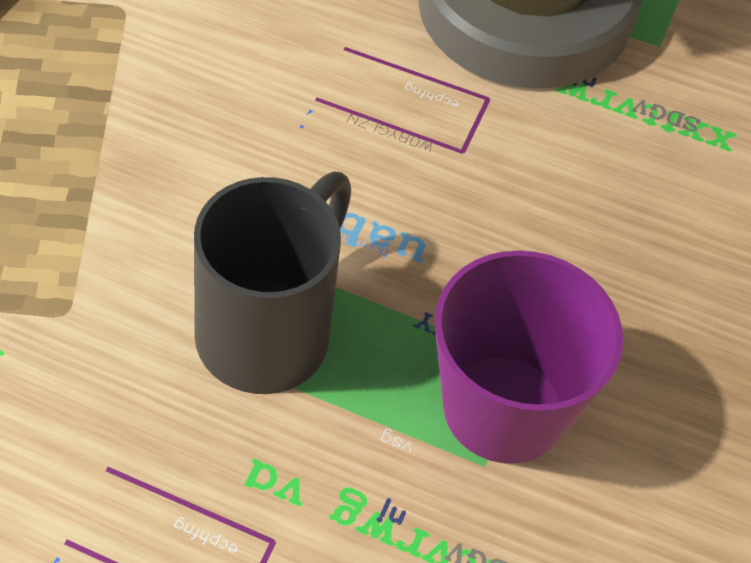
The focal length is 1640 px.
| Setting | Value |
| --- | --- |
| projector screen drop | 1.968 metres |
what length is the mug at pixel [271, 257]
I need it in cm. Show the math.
Distance from the camera ≈ 79.6 cm
Opposite edges: (272, 178), (272, 393)
Size in the image = 393 − 178 = 215 px
Real size = distance from the camera × size in the image / focal length = 79.6 × 215 / 1640 = 10.4 cm
